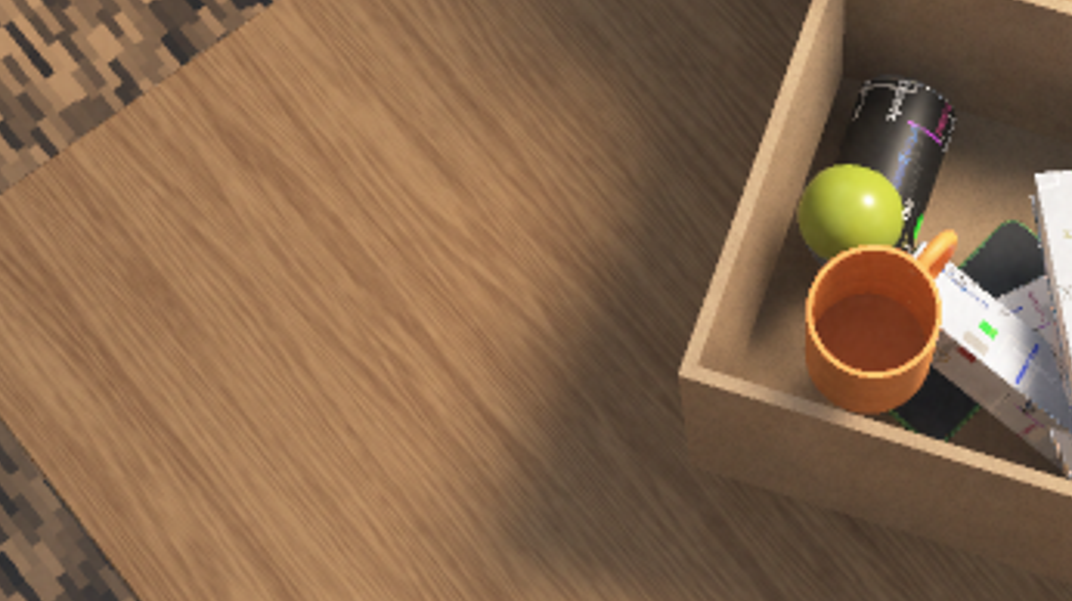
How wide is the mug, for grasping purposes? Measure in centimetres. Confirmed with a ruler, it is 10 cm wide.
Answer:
10
